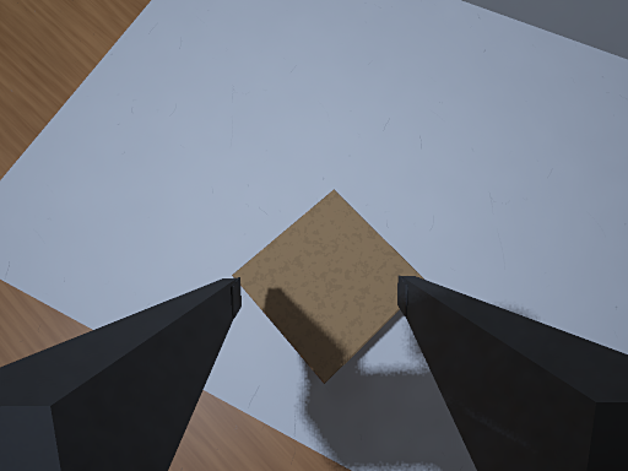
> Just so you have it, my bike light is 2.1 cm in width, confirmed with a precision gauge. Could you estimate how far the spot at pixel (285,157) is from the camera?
I'd say 26.2 cm.
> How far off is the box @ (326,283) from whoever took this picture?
Approximately 19.9 cm.
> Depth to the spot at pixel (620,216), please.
It's about 25.2 cm away.
